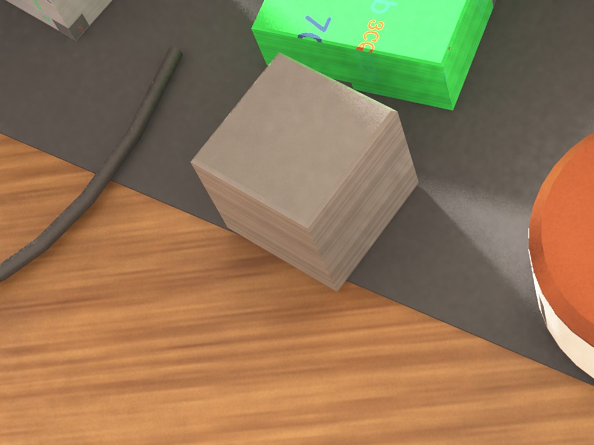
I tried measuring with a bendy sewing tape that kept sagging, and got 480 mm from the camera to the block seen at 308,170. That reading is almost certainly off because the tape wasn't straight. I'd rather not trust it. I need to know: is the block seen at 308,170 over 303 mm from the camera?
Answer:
yep
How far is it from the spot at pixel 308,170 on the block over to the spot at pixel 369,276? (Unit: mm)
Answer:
50
